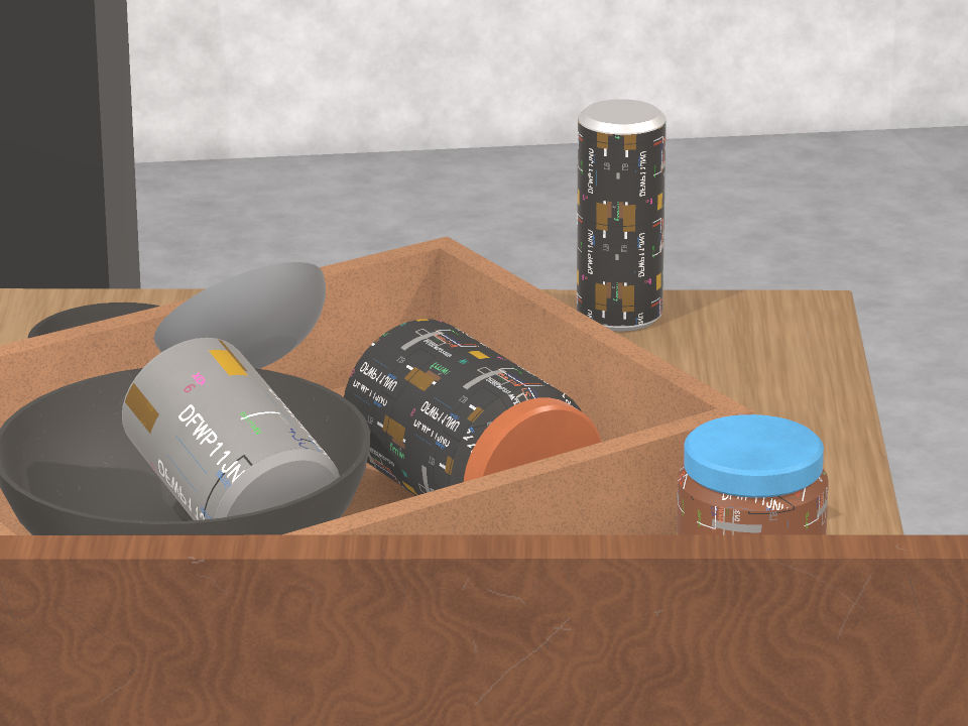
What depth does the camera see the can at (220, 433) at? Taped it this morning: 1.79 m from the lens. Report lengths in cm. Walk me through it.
Depth = 179.0 cm (your figure)
There's nothing to calculate: the depth is 179.0 cm.
